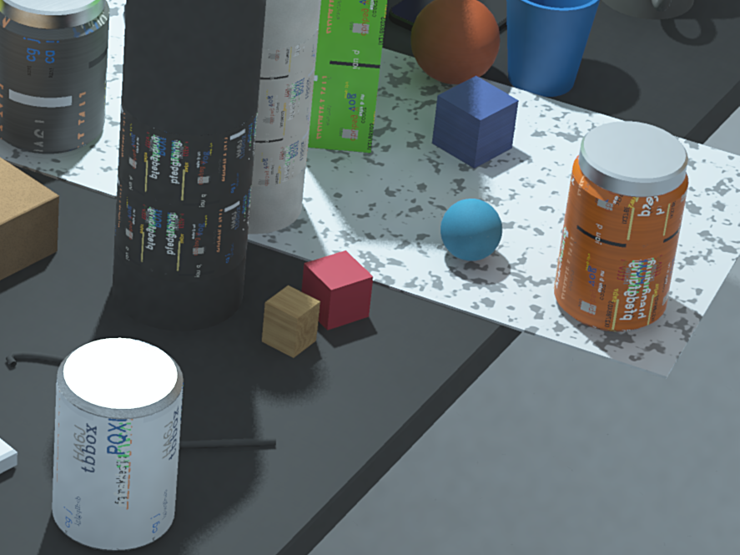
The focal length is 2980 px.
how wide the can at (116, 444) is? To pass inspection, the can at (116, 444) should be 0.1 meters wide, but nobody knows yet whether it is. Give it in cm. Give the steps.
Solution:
Depth ~ 175.8 cm
Edges: (54, 441), (177, 448)
Span in pixels = sqrt((177 - 54)**2 + (448 - 441)**2) = 123 px
Physical span = depth * span in pixels / focal length = 175.8 * 123 / 2980 = 7.3 cm
